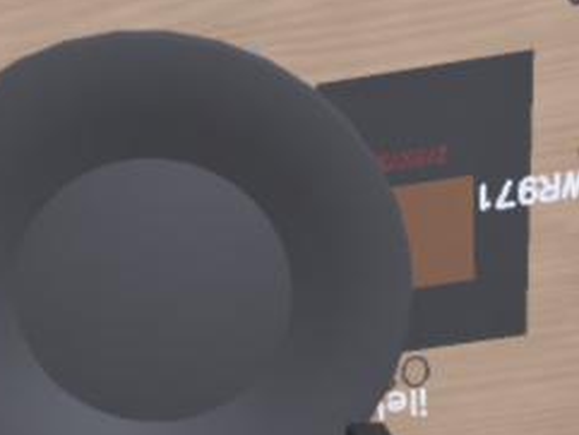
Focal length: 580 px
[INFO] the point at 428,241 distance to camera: 24.4 cm
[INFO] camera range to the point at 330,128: 20.9 cm
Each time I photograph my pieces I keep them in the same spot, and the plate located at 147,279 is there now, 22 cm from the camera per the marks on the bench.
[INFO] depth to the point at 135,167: 21.1 cm
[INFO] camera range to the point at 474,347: 25.3 cm
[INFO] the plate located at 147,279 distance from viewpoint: 22 cm
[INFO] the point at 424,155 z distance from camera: 23.3 cm
